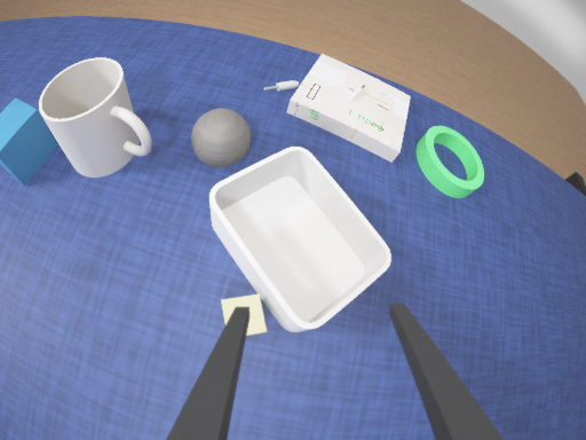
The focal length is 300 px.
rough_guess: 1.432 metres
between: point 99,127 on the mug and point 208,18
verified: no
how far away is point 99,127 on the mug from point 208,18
Looks like 1.65 metres.
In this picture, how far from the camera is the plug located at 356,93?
Maybe 0.337 metres.
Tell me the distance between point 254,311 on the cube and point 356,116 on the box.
Estimated: 0.244 metres.
